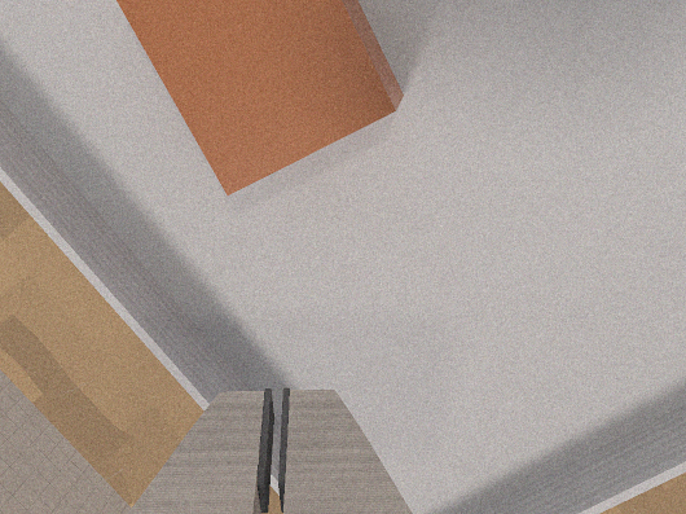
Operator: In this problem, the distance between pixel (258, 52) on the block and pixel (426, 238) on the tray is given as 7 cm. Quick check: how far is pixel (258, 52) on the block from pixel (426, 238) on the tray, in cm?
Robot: 7cm
